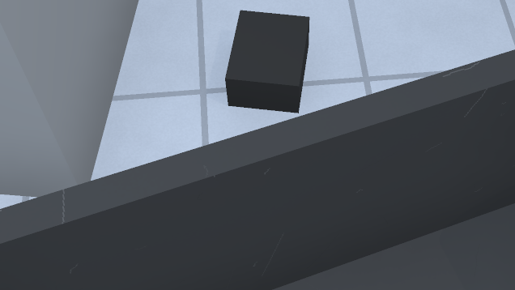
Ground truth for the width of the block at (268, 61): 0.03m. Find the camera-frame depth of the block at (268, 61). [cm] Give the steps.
Real size = 3.0 cm (as stated)
Opposite edges: (229, 57), (305, 65)
Size in pixels = sqrt((305 - 229)**2 + (65 - 57)**2) = 76 px
Focal length ~ 750 px
Distance = focal length * real size / size in pixels = 750 * 3.0 / 76 = 29.6 cm
